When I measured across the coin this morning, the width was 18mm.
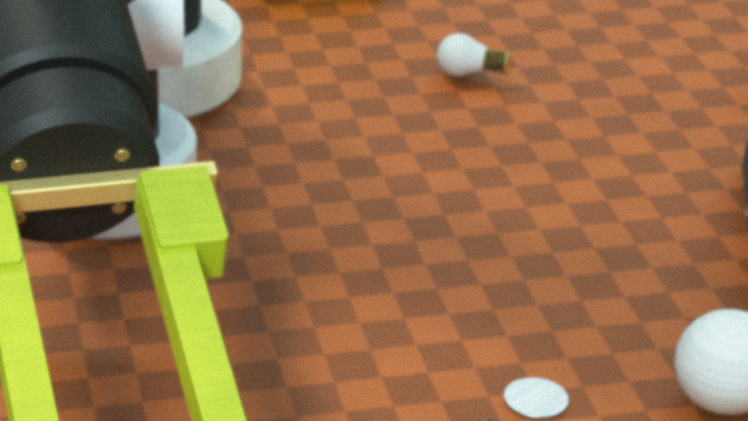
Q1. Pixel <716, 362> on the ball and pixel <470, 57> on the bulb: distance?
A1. 210mm

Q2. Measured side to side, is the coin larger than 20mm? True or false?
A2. false

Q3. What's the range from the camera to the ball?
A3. 501mm

